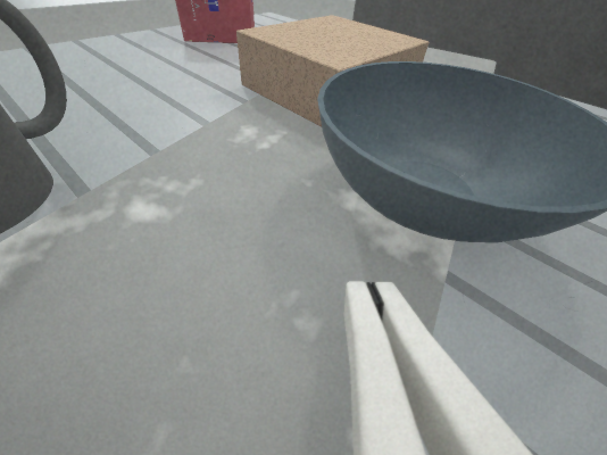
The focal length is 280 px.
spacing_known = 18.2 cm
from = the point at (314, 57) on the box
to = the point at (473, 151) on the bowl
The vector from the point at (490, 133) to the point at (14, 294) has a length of 37.4 cm.
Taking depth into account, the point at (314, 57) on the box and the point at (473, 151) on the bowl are 18.2 cm apart.
